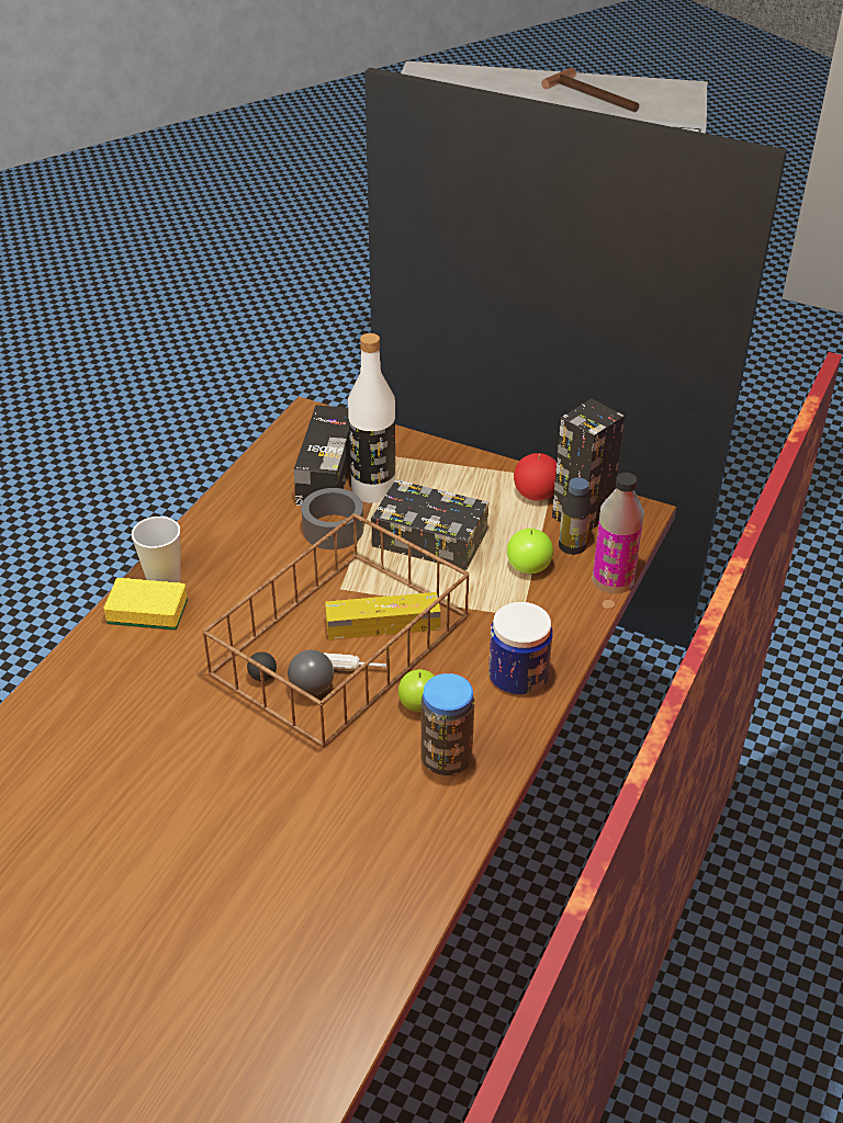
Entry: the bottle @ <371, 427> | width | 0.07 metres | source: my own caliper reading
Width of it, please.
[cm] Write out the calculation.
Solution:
True span ≈ 7.0 cm (given)
No estimate is needed, so the answer is 7.0 cm.
